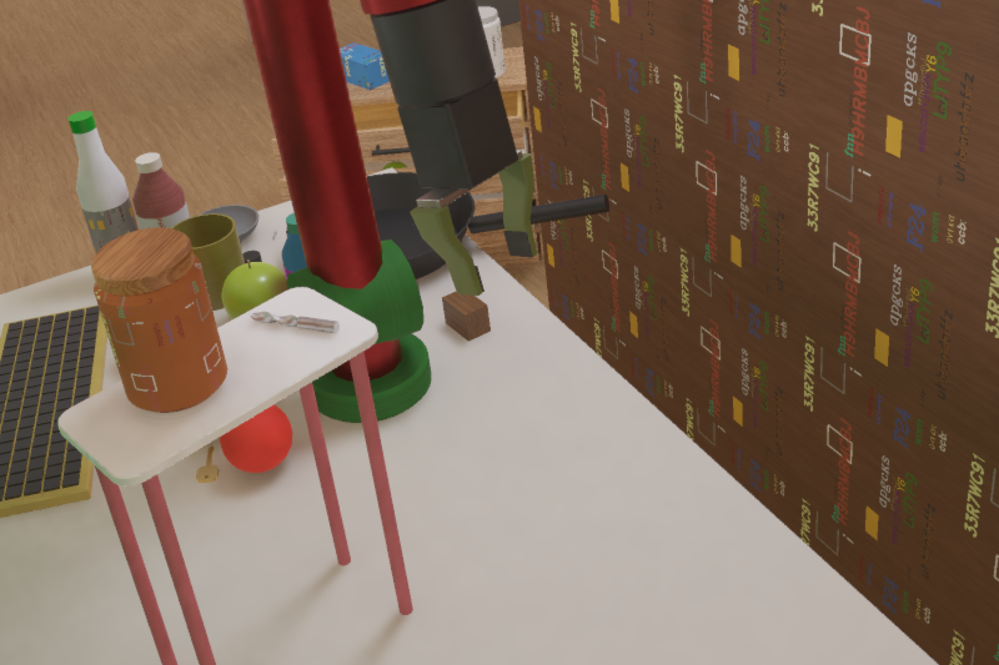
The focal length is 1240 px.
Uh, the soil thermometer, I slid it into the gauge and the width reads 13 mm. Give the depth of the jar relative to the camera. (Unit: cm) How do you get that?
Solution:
Real span ≈ 7.1 cm
Endpoints: (107, 334), (211, 306)
Apparent span = √((211 − 107)² + (334 − 306)²) = 108 px
Depth = focal length × real span ÷ apparent span = 1240 × 7.1 ÷ 108 = 81.5 cm
